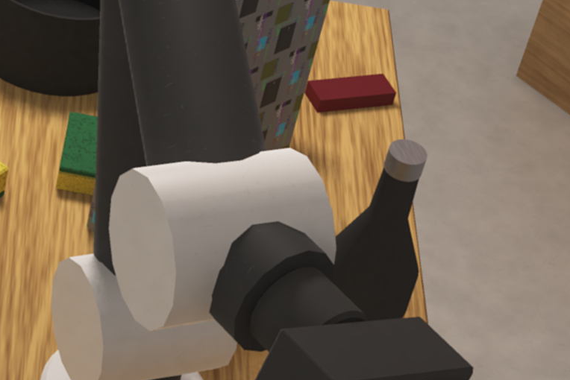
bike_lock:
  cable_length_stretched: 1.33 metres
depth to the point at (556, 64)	3.41 metres
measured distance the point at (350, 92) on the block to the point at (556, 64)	1.34 metres
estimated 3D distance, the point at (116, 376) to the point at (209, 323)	0.08 metres
